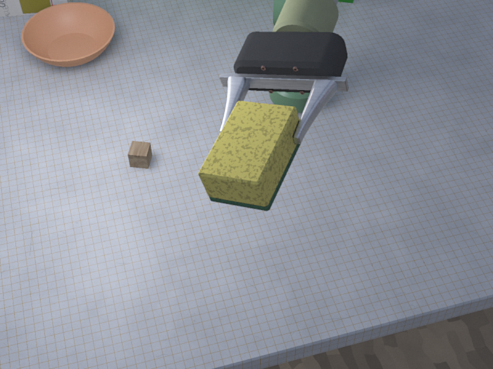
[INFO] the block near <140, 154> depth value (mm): 999
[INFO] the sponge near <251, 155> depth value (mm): 680
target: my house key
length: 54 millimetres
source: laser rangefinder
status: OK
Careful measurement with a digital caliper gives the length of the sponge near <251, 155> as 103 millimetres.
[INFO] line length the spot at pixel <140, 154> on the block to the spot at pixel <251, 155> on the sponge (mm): 351
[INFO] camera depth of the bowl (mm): 1193
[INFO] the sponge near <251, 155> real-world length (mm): 103
